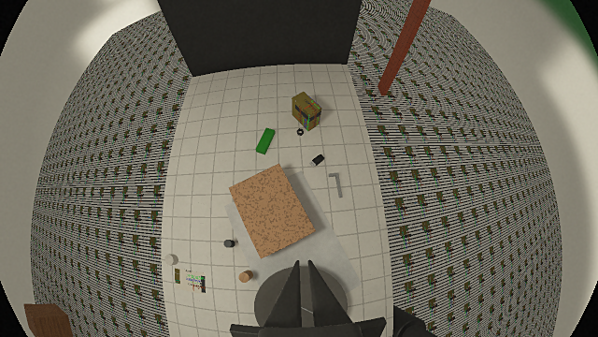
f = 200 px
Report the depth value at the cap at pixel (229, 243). 380 mm.
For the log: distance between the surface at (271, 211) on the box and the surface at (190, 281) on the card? 271 mm.
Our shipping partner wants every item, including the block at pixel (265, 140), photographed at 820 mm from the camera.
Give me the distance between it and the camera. 484 mm.
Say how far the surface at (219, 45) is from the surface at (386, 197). 1304 mm.
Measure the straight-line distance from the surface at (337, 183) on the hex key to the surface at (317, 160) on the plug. 72 mm.
